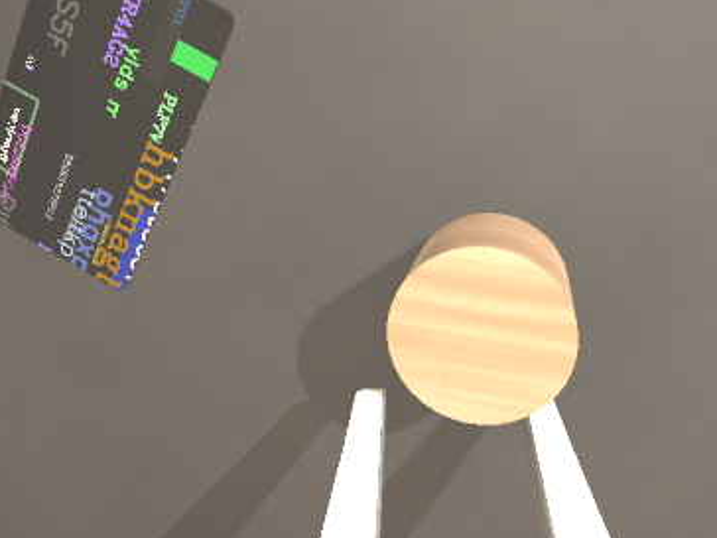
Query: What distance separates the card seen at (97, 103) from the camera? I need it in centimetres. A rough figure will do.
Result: 18 centimetres
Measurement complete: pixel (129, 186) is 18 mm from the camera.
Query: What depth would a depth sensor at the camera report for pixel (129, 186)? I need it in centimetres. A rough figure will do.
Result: It looks closer to 18 centimetres, so I'd double-check that 18 mm.
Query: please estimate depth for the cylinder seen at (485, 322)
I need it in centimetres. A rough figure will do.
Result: 14 centimetres
